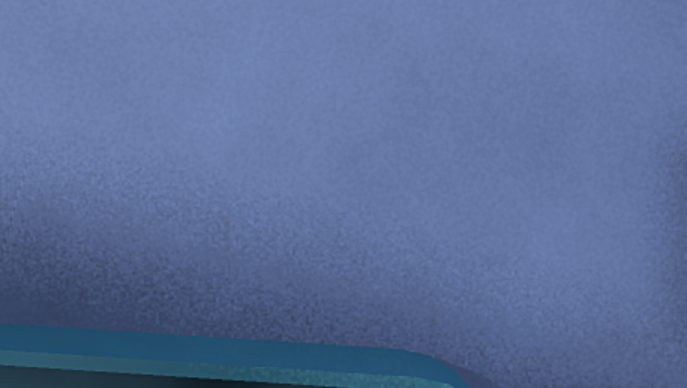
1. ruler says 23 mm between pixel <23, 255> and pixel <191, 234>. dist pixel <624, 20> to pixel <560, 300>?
39 mm
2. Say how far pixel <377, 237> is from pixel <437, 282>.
10 mm
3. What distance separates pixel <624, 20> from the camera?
135 mm
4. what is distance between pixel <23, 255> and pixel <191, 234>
23 mm
